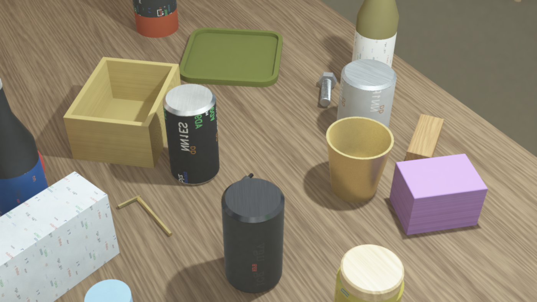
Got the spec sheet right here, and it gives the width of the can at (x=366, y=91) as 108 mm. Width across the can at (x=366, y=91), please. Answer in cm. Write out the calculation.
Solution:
Real span ≈ 10.8 cm (as stated)
There's nothing to calculate: the width is 10.8 cm.
